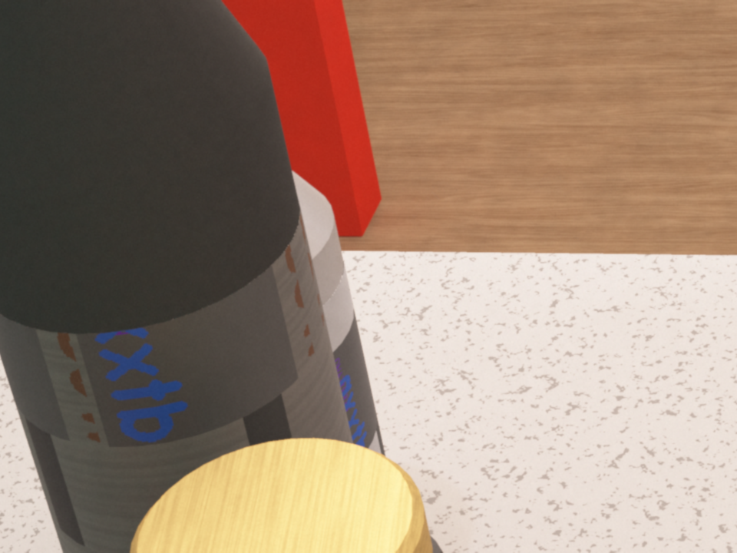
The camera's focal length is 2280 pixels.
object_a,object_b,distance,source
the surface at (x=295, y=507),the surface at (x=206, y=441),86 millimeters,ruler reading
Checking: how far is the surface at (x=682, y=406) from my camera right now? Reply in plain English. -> The camera is 849 millimeters from the surface at (x=682, y=406).
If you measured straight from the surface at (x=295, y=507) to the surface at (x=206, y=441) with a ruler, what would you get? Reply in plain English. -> Using the given value, 86 millimeters.
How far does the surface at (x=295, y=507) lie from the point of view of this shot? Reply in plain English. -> The depth is 554 millimeters.
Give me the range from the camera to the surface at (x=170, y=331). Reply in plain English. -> It's 614 millimeters away.
